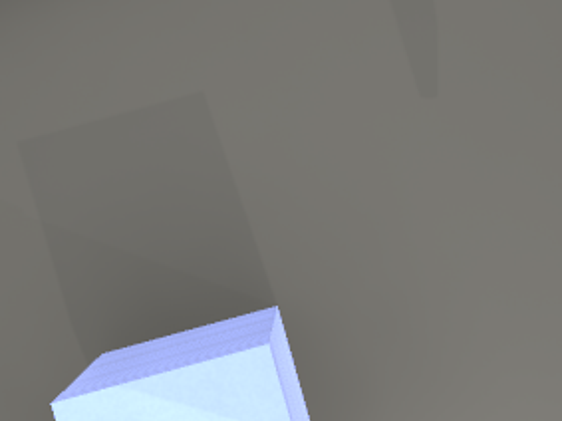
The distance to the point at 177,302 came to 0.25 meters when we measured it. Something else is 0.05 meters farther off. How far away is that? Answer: 0.3 meters
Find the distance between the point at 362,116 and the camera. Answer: 0.245 meters
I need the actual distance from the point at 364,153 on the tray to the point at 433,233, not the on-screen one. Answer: 0.028 meters
